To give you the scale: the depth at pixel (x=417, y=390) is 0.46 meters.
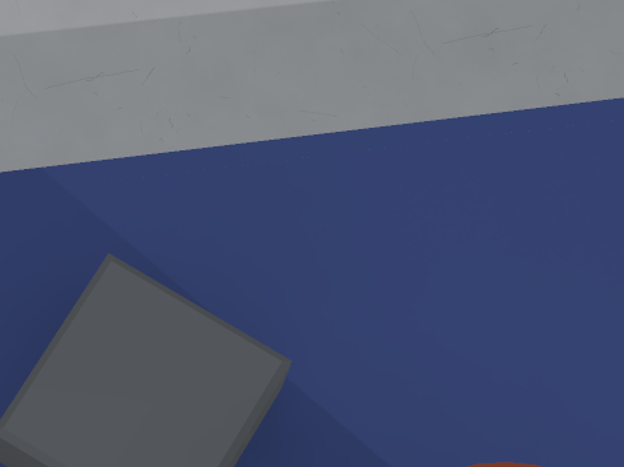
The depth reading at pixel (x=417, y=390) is 0.46 meters.
